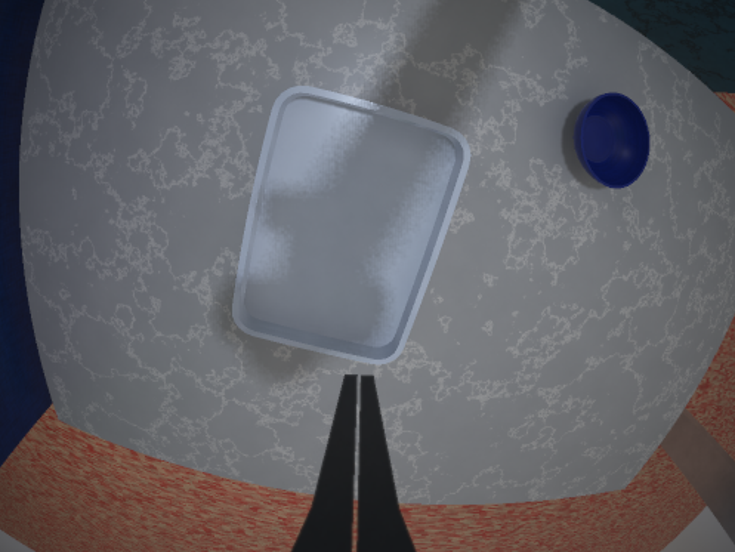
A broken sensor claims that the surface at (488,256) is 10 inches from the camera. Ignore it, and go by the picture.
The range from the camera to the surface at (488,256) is 16 inches.
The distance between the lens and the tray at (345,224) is 15 inches.
